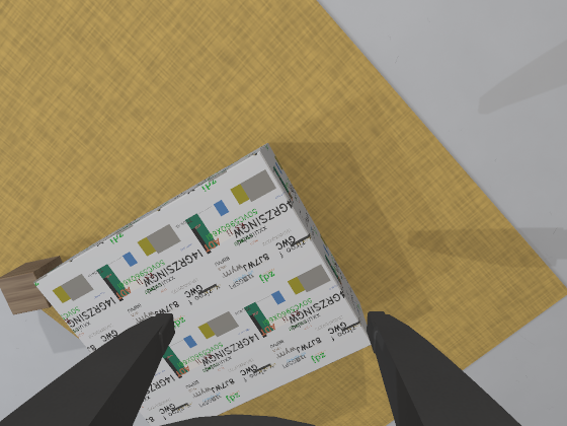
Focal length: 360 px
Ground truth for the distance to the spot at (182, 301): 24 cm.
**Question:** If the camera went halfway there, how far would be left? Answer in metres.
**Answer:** That comes to 0.12 metres.

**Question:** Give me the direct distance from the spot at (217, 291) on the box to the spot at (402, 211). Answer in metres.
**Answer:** The direct distance between the spot at (217, 291) on the box and the spot at (402, 211) works out to 0.15 metres.

